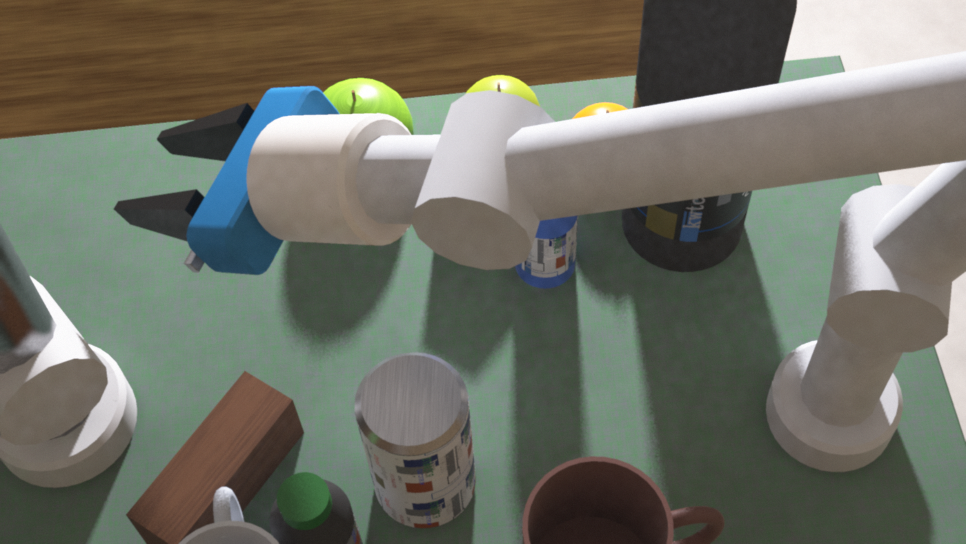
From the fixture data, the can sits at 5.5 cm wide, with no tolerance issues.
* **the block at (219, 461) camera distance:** 70.5 cm.
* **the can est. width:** 5.5 cm.
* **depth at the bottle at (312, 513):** 64 cm.
